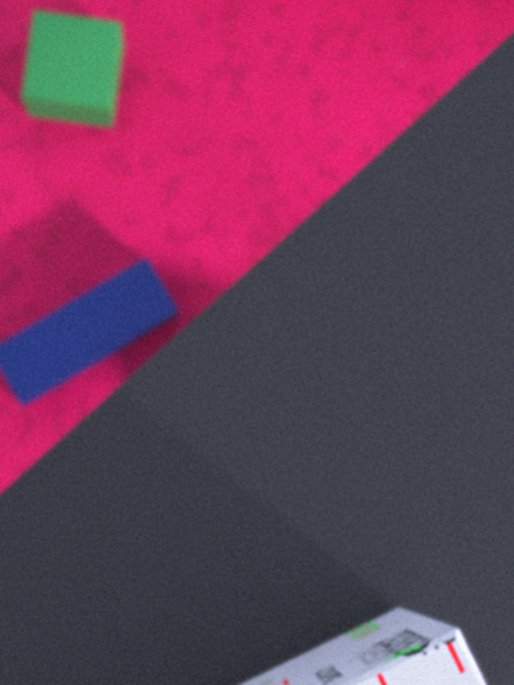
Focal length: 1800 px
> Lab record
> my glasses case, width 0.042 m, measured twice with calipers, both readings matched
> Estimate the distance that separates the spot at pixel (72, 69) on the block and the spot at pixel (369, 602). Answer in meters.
0.425
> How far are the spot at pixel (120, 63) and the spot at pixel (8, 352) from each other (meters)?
0.125
